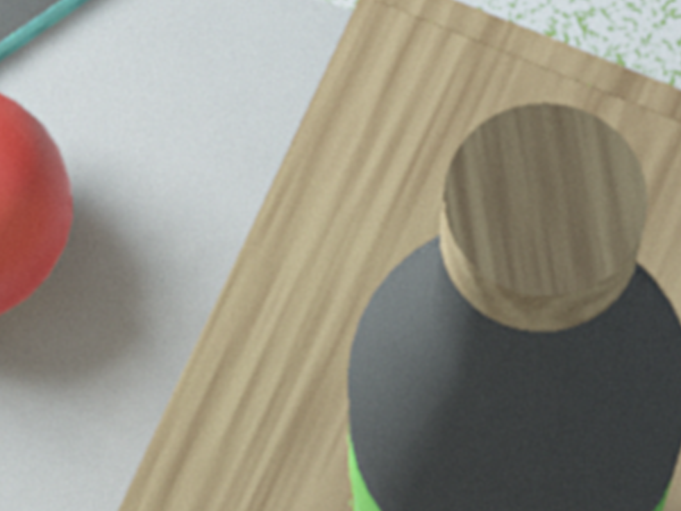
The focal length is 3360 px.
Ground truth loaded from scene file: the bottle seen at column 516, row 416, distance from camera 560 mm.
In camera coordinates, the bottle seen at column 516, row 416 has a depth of 560 mm.
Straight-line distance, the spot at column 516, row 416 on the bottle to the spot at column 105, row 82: 448 mm.
